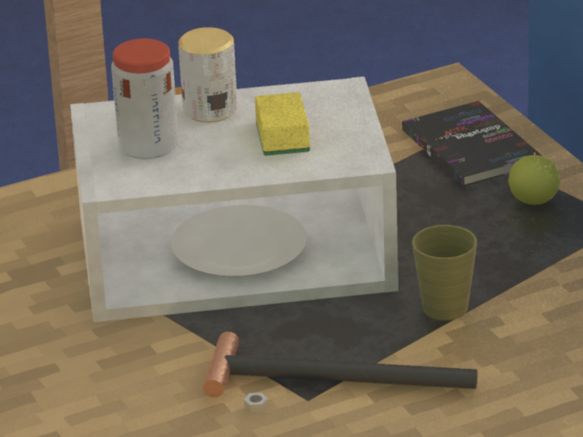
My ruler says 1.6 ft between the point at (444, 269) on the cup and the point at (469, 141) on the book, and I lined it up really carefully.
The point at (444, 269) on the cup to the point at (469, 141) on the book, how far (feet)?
1.6 ft
